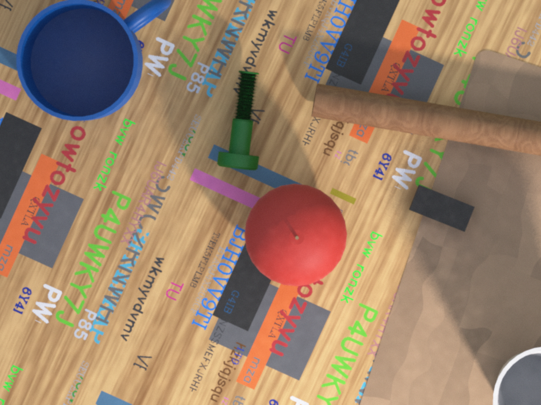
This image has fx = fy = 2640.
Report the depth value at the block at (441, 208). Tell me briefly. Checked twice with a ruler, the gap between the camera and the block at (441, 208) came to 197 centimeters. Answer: From what you told me, 197 centimeters.
